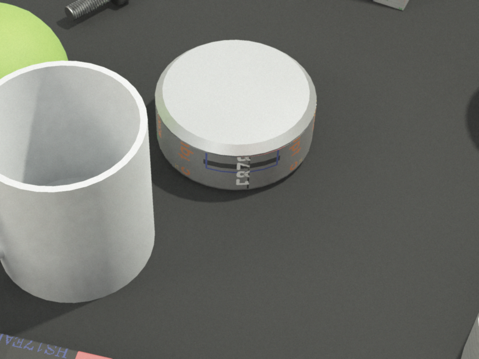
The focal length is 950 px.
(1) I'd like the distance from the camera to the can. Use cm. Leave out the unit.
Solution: 49
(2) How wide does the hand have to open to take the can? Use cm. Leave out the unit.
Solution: 8
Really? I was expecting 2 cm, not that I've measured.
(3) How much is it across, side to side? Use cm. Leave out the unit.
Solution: 8
